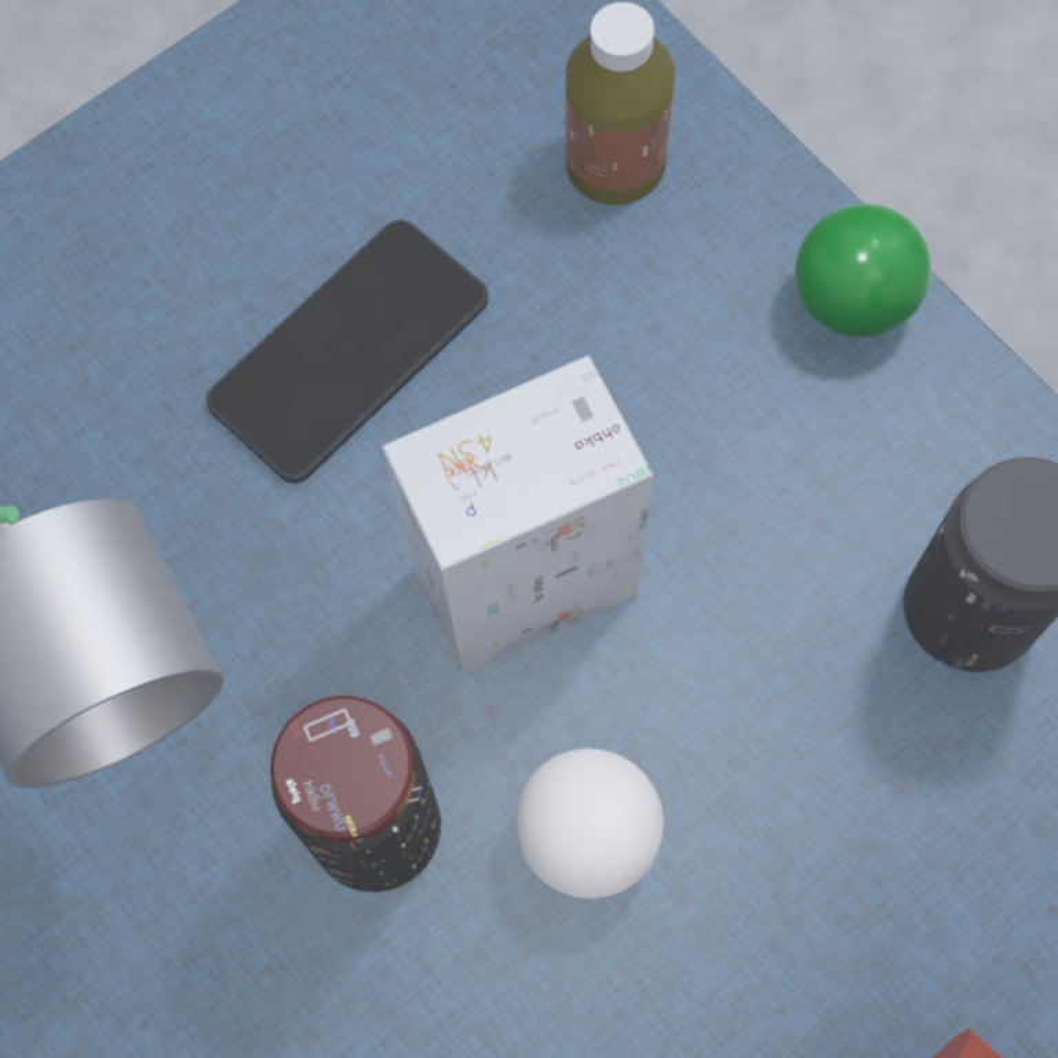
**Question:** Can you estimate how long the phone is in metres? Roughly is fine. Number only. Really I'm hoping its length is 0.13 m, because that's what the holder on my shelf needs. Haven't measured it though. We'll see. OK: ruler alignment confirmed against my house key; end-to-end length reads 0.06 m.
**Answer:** 0.15

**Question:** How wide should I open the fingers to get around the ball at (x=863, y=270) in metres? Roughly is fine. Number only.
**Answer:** 0.06

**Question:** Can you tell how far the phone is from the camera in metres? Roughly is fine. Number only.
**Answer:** 0.91

